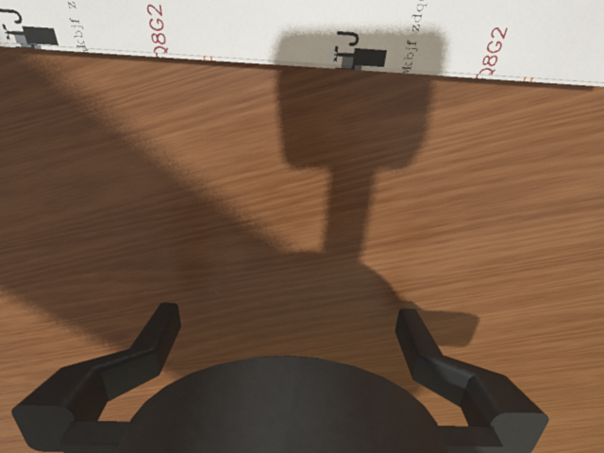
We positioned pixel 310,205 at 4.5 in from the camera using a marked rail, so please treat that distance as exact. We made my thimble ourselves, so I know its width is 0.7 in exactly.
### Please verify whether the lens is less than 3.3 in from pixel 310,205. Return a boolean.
false

